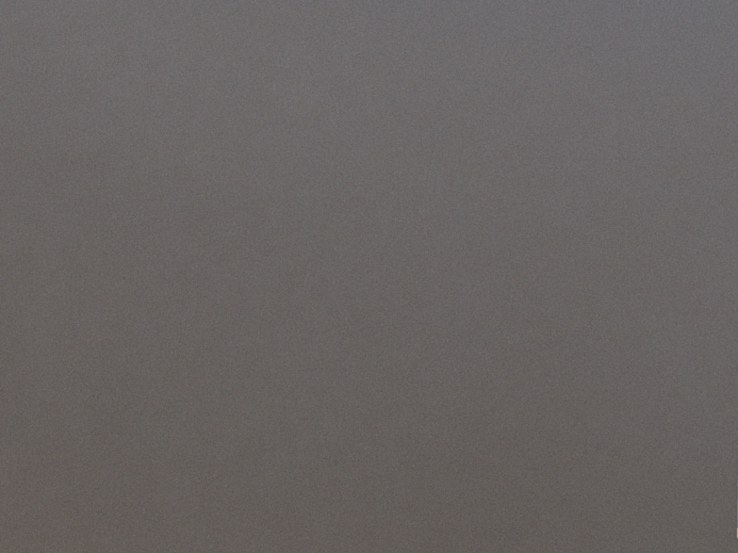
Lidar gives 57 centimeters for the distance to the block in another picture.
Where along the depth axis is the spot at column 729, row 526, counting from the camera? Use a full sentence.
The range from the camera to the spot at column 729, row 526 is 64.2 centimeters.
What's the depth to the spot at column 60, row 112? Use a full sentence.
The distance from the camera to the spot at column 60, row 112 is 60.2 centimeters.
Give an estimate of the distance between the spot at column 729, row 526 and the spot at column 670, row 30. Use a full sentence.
From the spot at column 729, row 526 to the spot at column 670, row 30 it is 25.9 centimeters.
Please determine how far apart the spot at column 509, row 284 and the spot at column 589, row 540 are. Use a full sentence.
The Euclidean distance from the spot at column 509, row 284 to the spot at column 589, row 540 measures 15.9 centimeters.
